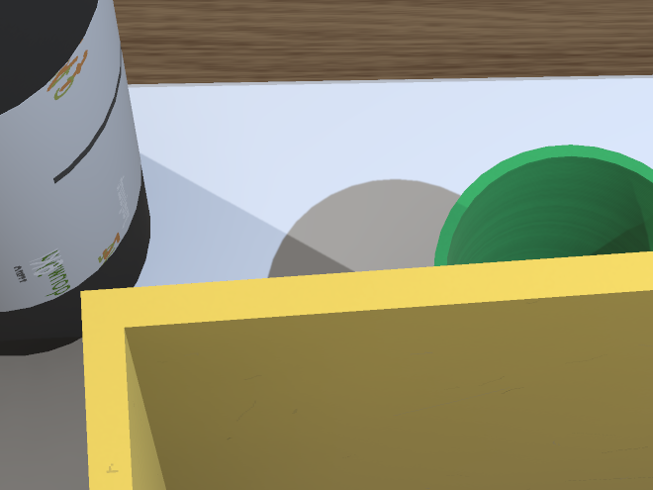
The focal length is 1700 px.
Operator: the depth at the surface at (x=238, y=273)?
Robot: 48.4 cm
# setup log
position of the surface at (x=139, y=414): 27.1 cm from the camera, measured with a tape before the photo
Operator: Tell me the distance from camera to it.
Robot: 27.1 cm
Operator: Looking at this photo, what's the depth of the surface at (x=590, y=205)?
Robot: 42.8 cm
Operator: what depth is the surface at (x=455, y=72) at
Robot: 151.2 cm
